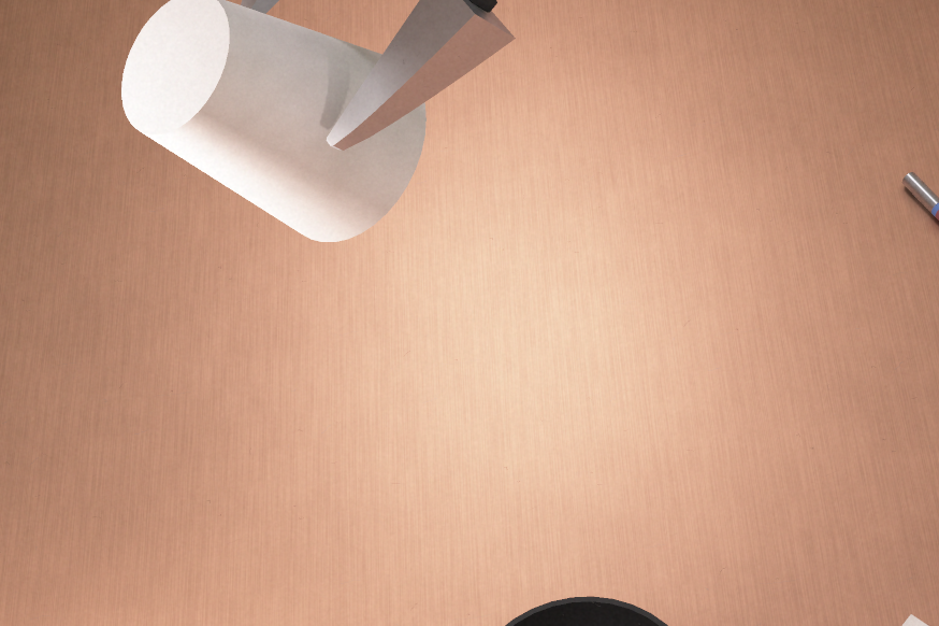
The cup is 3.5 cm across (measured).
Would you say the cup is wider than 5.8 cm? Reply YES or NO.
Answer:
NO.
